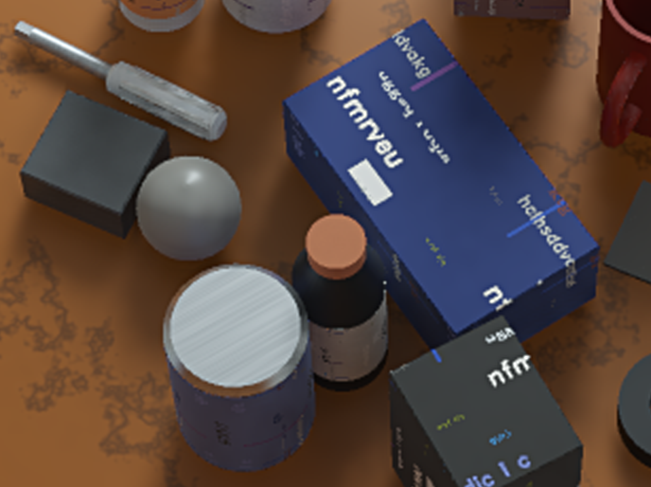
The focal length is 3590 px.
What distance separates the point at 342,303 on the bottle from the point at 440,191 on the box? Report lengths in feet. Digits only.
0.3
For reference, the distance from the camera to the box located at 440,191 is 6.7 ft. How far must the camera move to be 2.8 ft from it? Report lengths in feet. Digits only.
3.9
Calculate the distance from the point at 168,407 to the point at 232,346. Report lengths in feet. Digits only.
0.4
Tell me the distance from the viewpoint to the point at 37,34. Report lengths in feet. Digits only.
7.1
